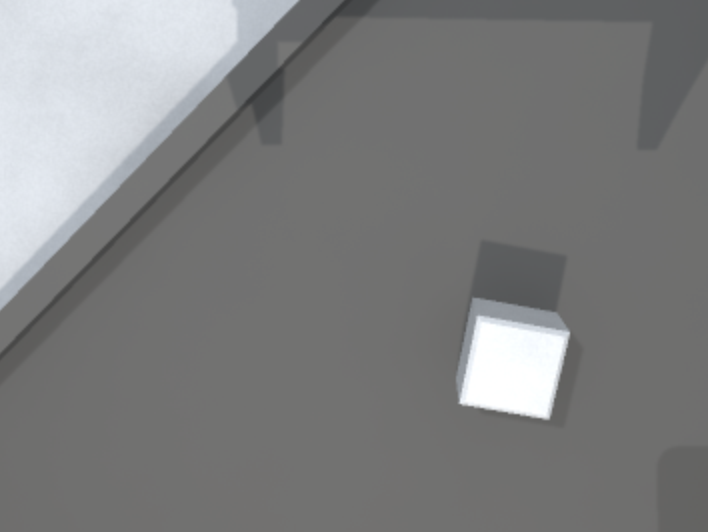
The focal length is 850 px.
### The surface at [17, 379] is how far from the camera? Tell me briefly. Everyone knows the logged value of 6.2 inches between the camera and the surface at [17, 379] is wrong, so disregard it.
The surface at [17, 379] sits 9.6 inches from the camera.

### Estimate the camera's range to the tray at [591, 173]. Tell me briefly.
Seen from the camera, the tray at [591, 173] lies at a depth of 8.7 inches.

